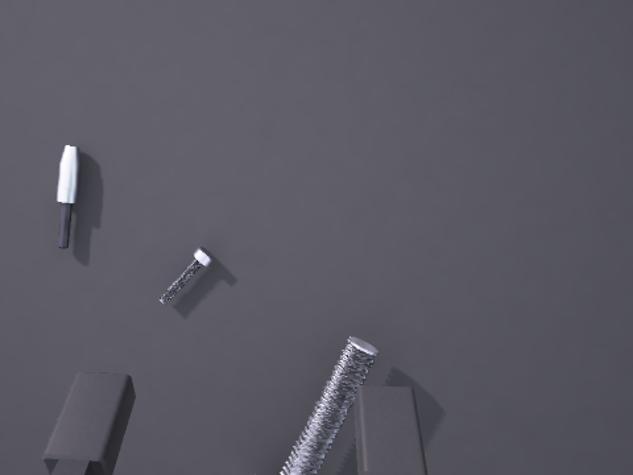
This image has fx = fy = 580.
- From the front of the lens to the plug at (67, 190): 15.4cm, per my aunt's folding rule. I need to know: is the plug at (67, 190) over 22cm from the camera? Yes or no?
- No.
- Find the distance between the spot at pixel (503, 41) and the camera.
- Around 15cm.
